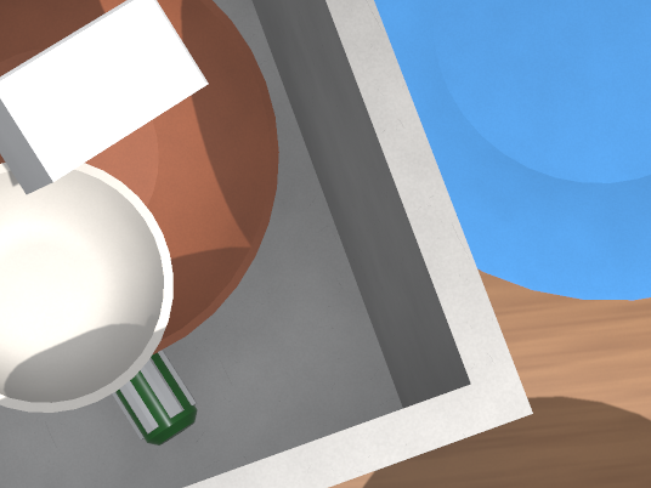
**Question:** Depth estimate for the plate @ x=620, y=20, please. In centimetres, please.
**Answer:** 63 centimeters

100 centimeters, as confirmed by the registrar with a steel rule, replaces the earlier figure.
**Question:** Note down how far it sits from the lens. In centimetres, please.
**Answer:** 100 centimeters

